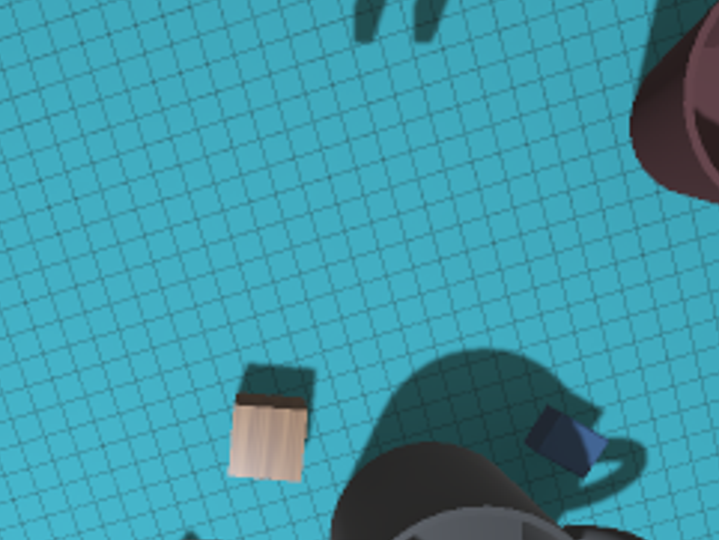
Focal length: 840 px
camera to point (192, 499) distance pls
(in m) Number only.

0.367

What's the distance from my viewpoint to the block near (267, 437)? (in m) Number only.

0.339

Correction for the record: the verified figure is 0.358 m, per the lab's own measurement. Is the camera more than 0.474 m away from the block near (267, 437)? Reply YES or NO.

NO

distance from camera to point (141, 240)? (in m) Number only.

0.382

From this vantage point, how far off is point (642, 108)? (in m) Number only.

0.382

